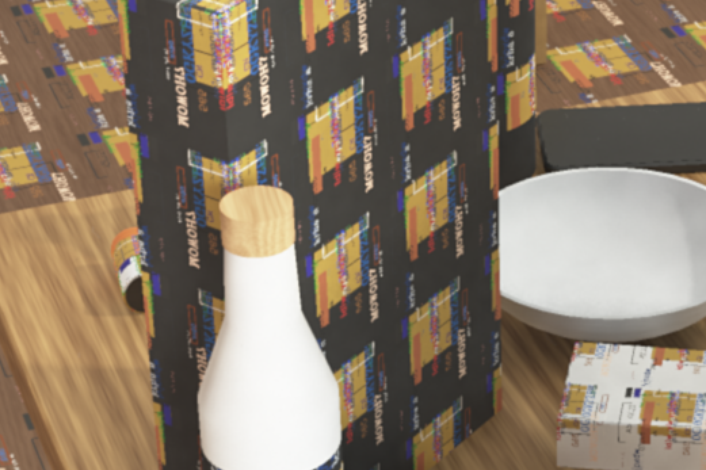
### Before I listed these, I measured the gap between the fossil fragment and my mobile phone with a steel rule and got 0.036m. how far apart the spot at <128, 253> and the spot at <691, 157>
Around 0.34m.

